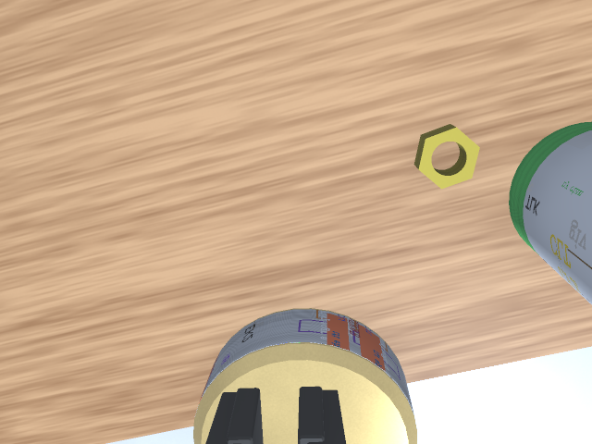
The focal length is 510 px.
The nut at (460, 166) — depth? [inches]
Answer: ~7.2 inches
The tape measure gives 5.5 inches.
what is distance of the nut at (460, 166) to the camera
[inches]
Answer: 5.5 inches
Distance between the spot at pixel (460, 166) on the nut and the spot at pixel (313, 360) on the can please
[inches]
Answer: ~2.6 inches
